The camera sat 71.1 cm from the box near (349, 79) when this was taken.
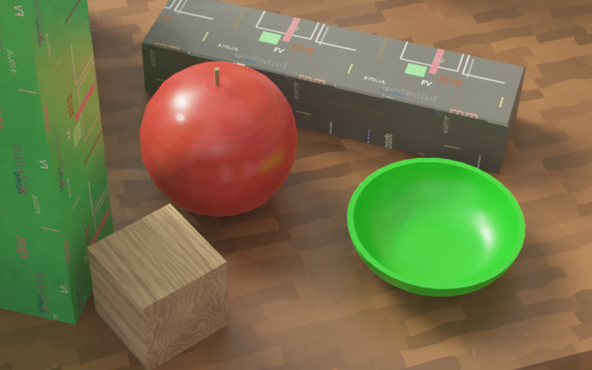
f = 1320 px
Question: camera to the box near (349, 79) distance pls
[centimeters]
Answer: 71.1 centimeters

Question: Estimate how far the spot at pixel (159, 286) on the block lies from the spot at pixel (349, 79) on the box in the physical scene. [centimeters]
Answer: about 17.9 centimeters

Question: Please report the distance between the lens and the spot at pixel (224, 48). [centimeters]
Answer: about 72.7 centimeters

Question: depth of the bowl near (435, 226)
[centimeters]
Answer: about 68.2 centimeters

